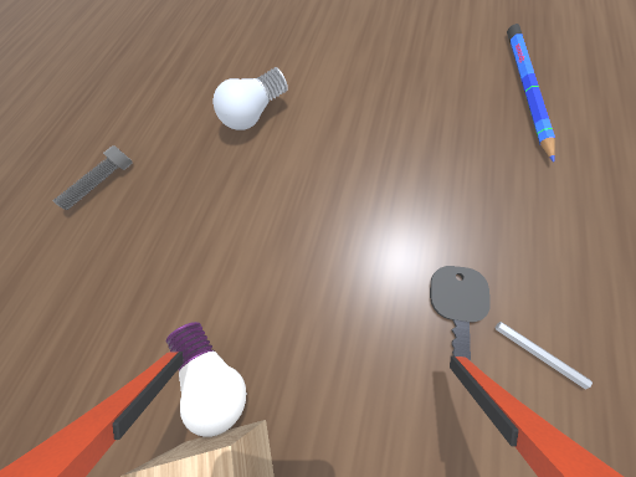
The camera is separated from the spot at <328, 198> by 0.168 metres.
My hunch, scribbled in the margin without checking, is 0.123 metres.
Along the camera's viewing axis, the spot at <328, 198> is 0.168 metres out.
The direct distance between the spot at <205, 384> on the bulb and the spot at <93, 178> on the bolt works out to 0.166 metres.
